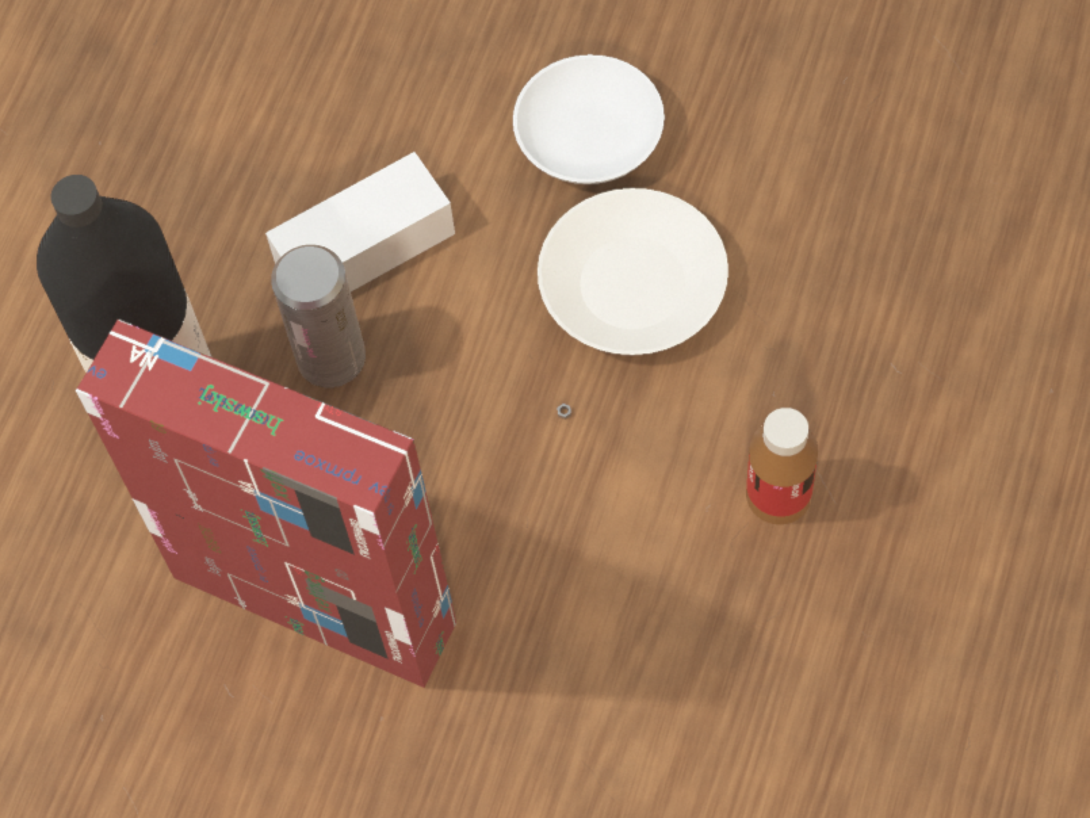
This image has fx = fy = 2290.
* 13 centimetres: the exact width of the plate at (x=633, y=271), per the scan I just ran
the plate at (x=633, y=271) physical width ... 13 centimetres
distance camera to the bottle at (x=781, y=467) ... 143 centimetres
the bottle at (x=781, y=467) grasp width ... 4 centimetres
